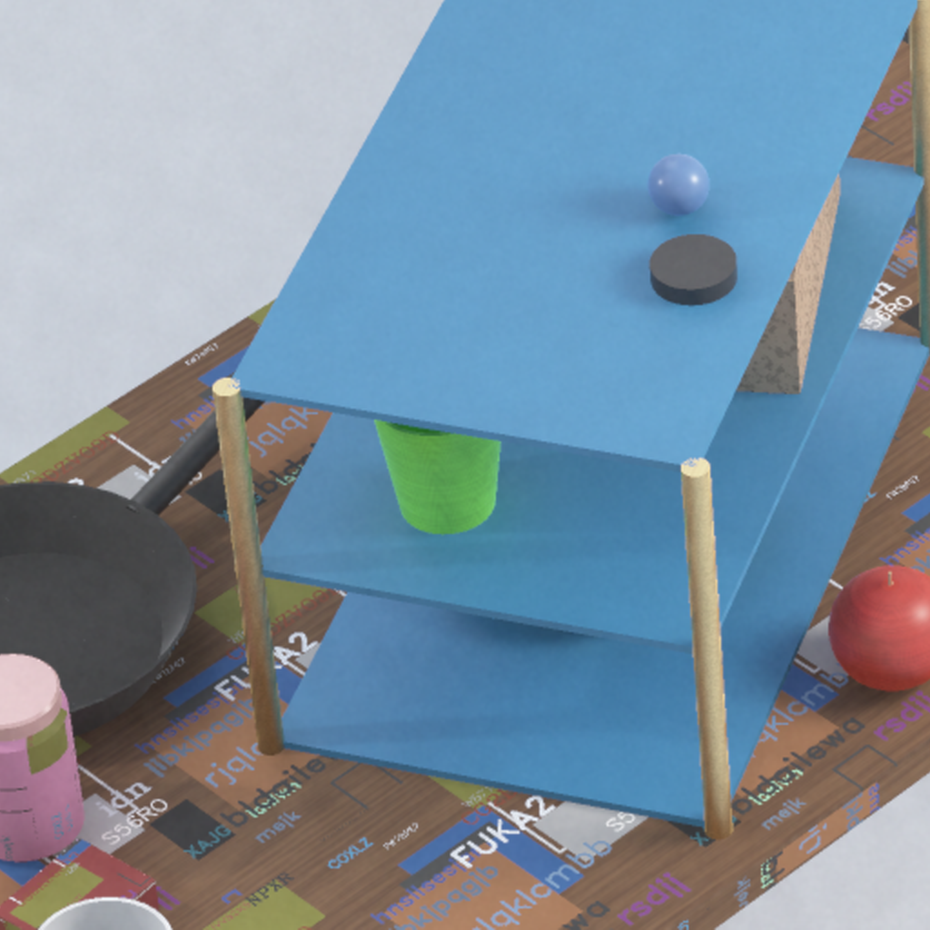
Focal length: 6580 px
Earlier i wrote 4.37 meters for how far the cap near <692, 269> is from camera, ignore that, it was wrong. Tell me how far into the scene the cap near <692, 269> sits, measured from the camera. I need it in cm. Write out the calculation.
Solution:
Real size ≈ 5.4 cm
Endpoints: (651, 269), (736, 269)
Size in the image = 736 - 651 = 85 px
Distance from the camera = focal length × real size / size in the image = 6580 × 5.4 / 85 = 418.0 cm
